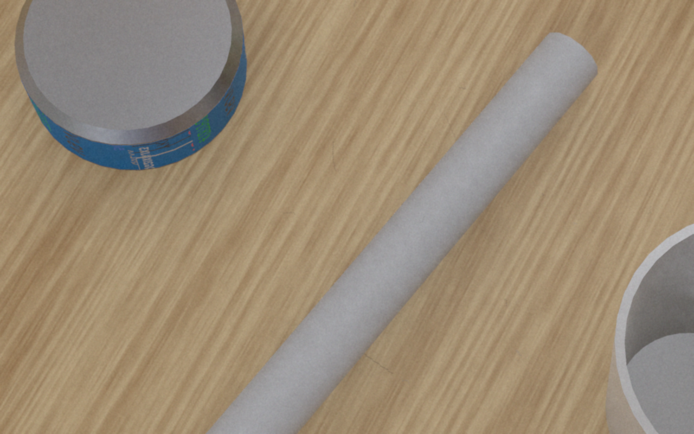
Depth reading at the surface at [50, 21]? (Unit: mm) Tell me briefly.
About 551 millimetres.
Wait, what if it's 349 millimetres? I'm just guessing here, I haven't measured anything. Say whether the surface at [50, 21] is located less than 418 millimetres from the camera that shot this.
no
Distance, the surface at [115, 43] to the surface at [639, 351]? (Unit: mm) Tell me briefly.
~224 millimetres
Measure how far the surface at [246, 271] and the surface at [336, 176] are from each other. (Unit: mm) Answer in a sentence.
My estimate is 51 millimetres.
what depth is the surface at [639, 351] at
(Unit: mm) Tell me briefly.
Close to 545 millimetres.
